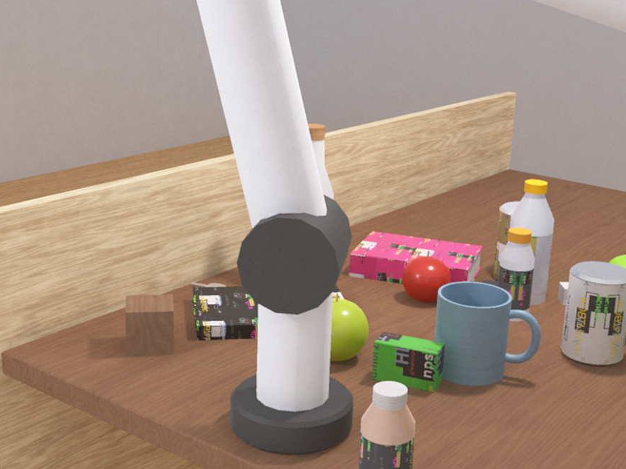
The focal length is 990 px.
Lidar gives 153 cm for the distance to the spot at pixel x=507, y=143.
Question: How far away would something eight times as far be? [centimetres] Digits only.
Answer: 1224

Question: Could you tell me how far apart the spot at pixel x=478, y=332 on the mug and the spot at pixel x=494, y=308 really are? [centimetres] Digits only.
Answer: 2.3

